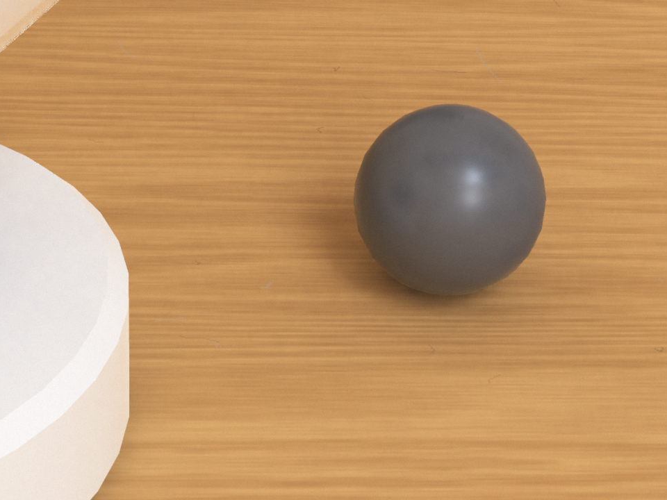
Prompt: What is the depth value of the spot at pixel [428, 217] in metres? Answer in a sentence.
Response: Measured from the camera, the spot at pixel [428, 217] is 0.367m away.

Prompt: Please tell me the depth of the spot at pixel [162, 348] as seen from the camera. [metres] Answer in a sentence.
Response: The camera sees the spot at pixel [162, 348] at a depth of 0.372m.

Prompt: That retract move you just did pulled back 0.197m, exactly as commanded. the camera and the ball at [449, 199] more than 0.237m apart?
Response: Yes.

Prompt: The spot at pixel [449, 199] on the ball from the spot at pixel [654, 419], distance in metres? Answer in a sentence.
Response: The direct distance between the spot at pixel [449, 199] on the ball and the spot at pixel [654, 419] works out to 0.063m.

